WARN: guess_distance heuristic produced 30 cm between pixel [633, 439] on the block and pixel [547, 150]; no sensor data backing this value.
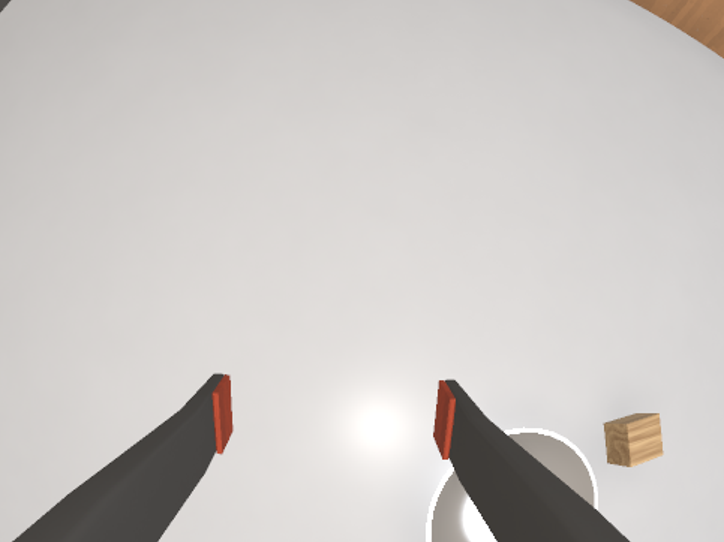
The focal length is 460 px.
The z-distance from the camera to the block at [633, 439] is 26.9 cm.
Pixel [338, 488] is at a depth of 28.1 cm.
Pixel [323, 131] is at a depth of 35.1 cm.
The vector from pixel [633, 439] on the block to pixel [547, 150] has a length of 24.1 cm.
